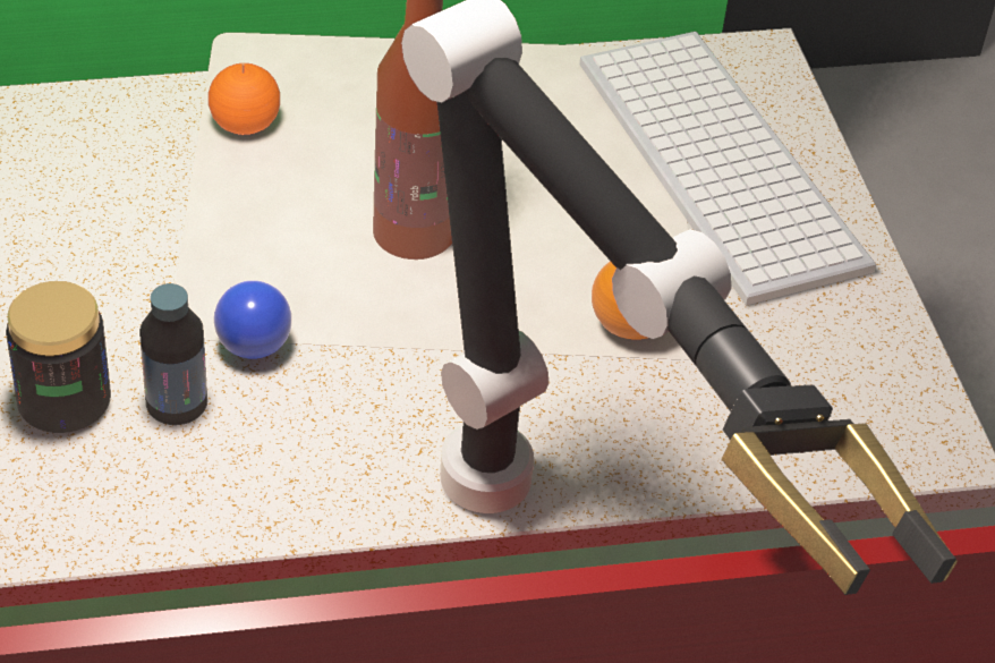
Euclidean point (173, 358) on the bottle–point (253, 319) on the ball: 9 centimeters.
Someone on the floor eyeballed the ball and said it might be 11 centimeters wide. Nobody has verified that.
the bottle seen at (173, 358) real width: 5 centimeters.
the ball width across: 6 centimeters.
